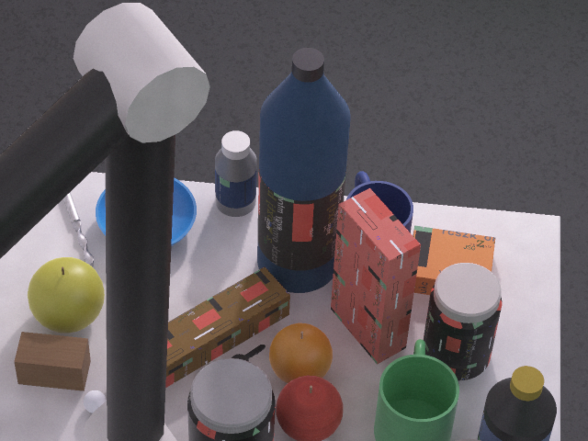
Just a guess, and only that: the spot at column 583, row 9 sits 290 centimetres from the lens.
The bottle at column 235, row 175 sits 180 centimetres from the camera.
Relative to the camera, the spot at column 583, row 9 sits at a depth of 294.8 centimetres.
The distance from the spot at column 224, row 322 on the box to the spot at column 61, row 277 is 17.2 centimetres.
